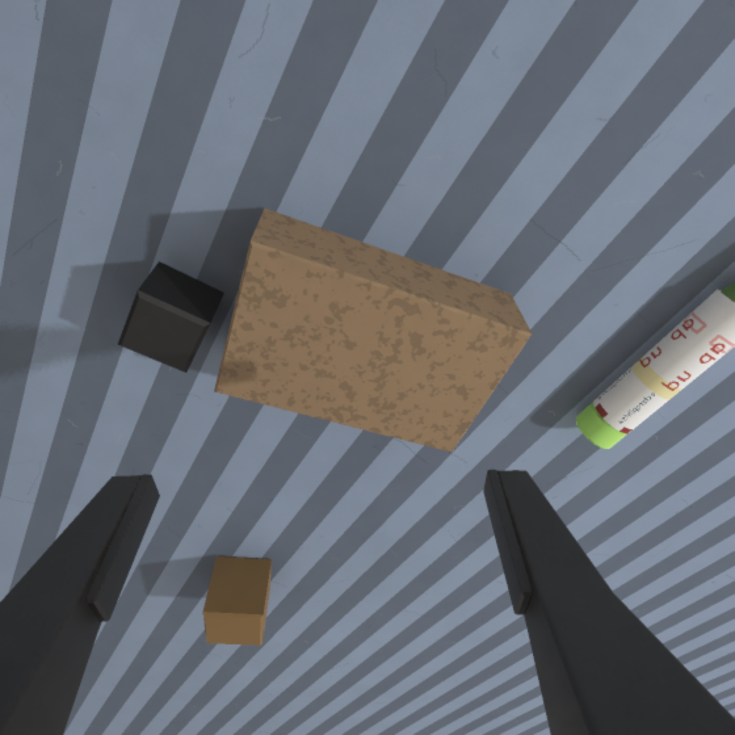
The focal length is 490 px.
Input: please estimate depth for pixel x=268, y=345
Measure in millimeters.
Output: 151
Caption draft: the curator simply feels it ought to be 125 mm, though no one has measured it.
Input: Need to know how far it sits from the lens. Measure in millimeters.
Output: 151
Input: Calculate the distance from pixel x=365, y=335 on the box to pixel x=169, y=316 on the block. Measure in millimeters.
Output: 60
